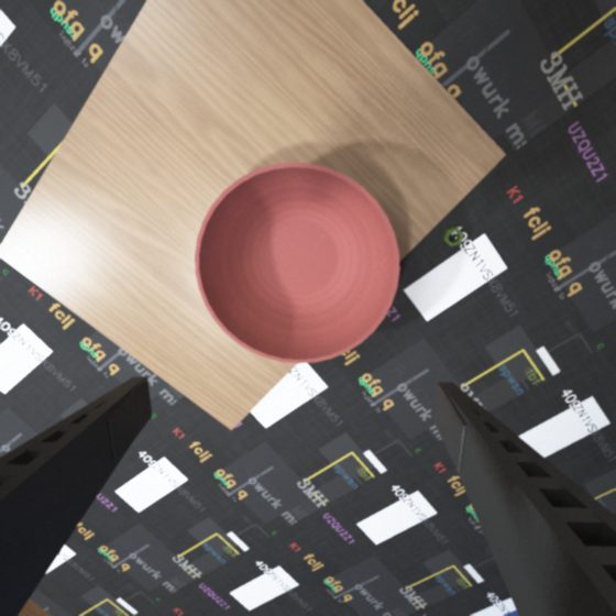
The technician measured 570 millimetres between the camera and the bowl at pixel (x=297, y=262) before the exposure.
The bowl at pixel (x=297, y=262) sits 570 millimetres from the camera.
